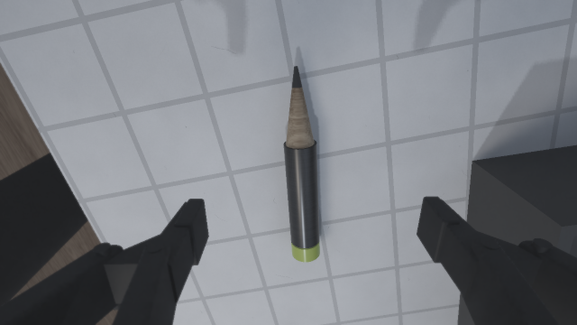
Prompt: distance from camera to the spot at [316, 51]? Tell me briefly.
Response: Roughly 6.5 in.

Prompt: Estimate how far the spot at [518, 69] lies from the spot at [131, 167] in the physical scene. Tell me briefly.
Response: Somewhere around 9.1 in.

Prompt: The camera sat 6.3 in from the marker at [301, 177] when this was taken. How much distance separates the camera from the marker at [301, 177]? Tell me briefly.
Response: 6.3 in.

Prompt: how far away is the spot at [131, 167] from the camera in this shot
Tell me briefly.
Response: 6.9 in.

